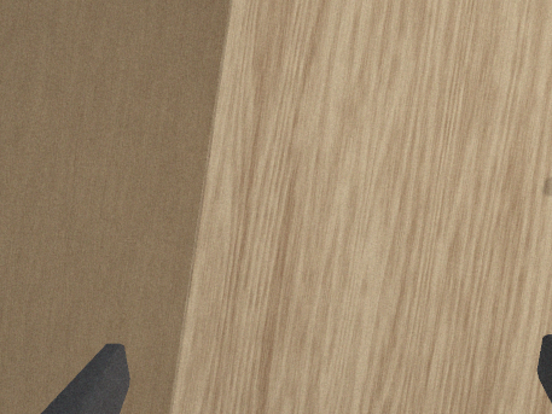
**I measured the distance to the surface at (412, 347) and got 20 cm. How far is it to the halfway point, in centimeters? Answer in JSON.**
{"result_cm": 10}

